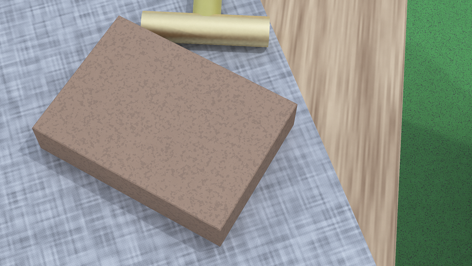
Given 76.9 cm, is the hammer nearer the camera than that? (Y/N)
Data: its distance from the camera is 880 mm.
N
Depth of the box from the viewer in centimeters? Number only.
80.5
